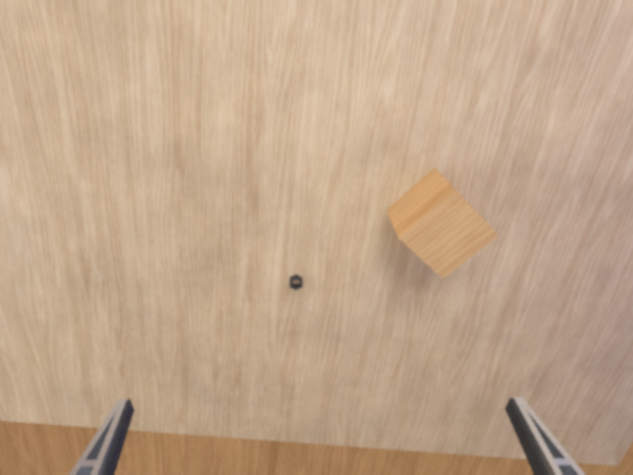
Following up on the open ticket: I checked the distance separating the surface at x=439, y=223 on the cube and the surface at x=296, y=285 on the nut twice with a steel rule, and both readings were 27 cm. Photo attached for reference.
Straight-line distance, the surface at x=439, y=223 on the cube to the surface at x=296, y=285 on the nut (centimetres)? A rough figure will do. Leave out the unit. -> 27
